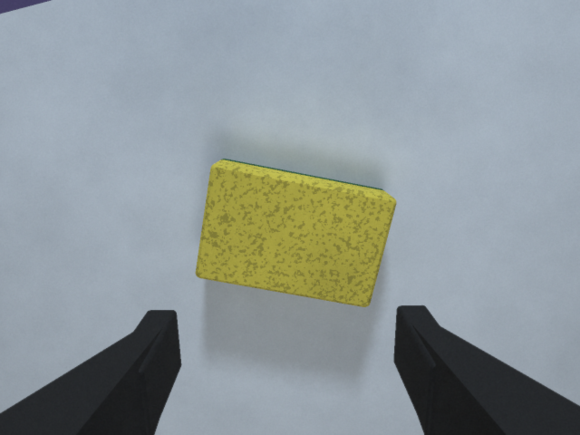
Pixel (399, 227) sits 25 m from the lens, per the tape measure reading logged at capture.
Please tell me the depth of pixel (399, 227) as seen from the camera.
It looks closer to 25.3 centimetres, so I'd double-check that 25 m.
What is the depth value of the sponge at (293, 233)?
22.2 centimetres
